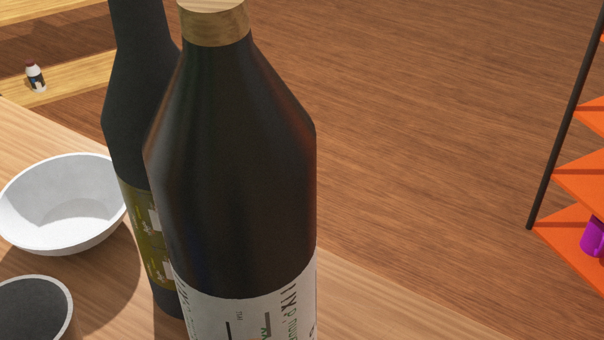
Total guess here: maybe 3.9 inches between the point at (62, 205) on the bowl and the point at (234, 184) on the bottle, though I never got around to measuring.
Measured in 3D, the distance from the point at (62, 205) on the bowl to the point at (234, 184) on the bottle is 14.8 inches.
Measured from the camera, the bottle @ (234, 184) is 11.1 inches away.
